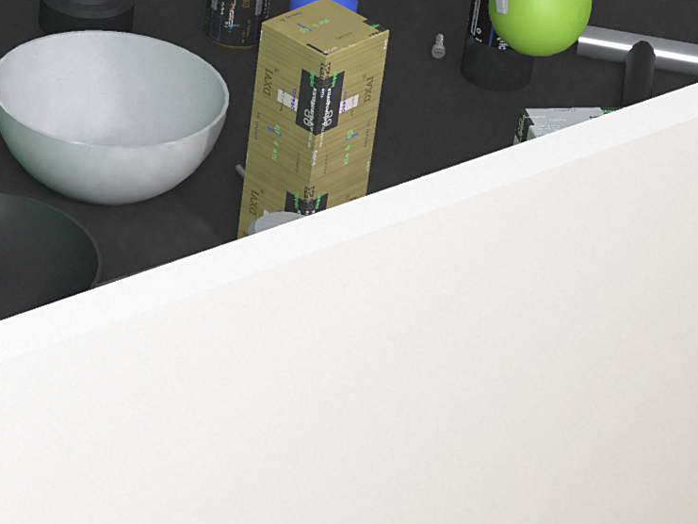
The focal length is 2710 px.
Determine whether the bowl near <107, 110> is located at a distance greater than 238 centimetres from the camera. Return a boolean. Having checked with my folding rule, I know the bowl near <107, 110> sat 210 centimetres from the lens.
False.
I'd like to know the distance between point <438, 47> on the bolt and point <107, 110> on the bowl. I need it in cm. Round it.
32
